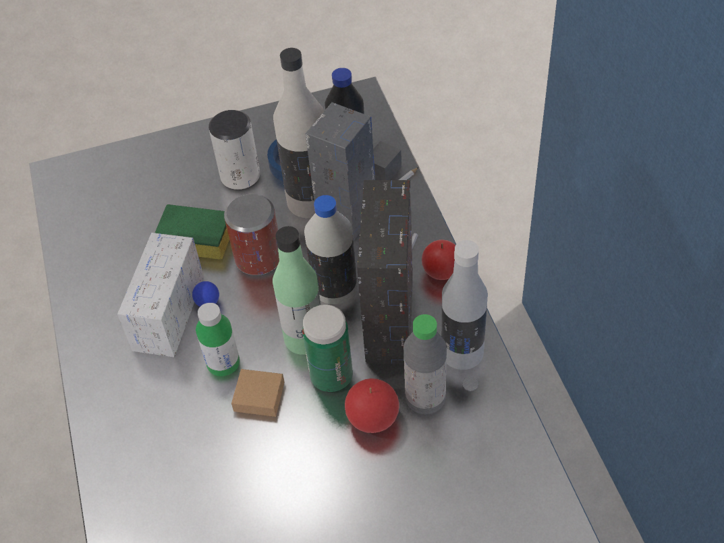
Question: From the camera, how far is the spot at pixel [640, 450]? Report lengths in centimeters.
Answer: about 205 centimeters

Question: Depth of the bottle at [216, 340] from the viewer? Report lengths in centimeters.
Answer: about 141 centimeters

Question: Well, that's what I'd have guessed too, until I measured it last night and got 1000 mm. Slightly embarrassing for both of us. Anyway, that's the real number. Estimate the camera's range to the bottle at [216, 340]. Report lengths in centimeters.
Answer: 100 centimeters

